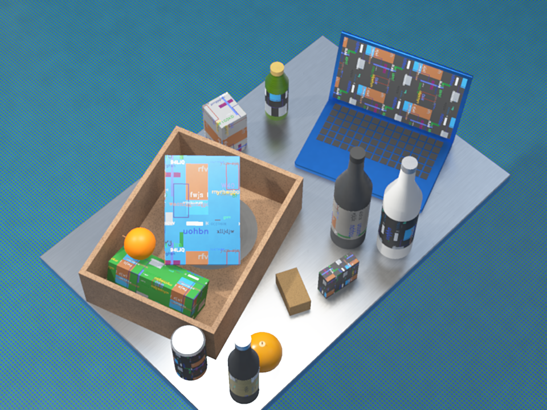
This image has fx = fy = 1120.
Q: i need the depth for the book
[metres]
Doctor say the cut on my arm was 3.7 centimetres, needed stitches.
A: Its depth is about 2.27m.
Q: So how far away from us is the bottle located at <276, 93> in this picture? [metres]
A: Roughly 2.47m from the viewpoint.
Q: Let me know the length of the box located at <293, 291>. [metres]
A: Around 0.09m long.
